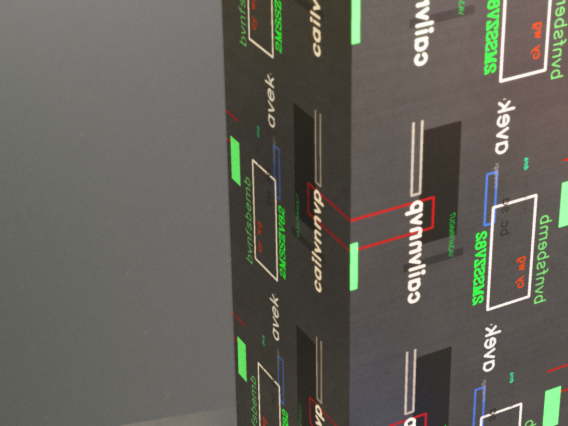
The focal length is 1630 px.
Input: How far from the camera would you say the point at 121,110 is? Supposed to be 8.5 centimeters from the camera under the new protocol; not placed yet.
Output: 279 centimeters or so.
